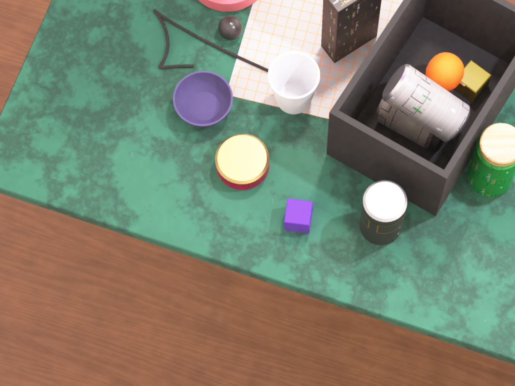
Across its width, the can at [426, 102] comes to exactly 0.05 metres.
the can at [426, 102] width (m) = 0.05
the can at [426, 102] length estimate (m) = 0.1
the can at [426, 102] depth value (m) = 1.66
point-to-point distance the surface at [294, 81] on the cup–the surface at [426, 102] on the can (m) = 0.21
